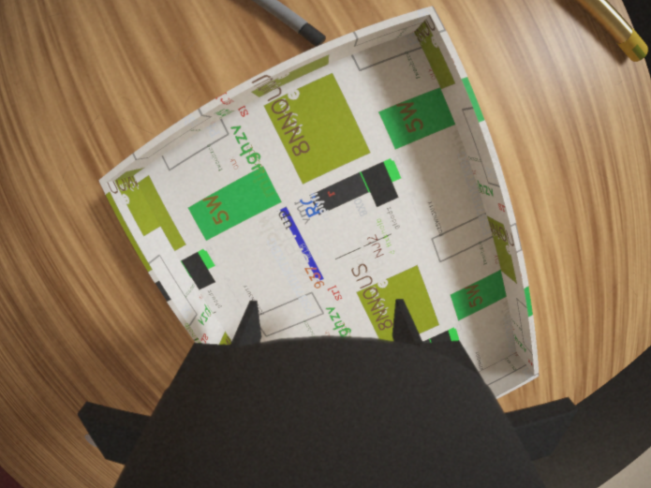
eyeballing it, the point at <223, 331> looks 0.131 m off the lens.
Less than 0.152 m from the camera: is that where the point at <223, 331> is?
No.
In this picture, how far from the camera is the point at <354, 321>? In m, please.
Approx. 0.182 m.
